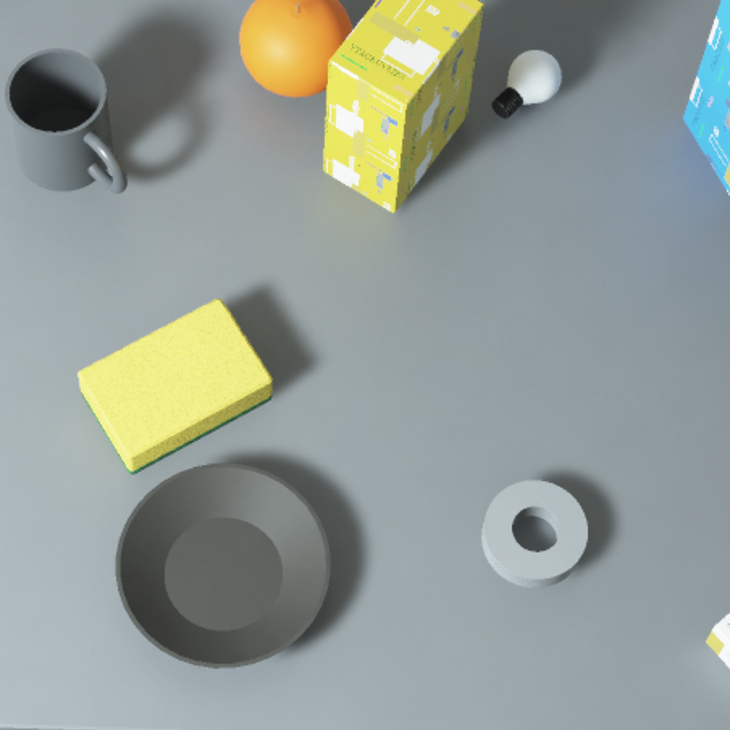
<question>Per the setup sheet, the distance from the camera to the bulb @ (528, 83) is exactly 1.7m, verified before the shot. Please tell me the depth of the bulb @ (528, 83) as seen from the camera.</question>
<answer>1.7m</answer>
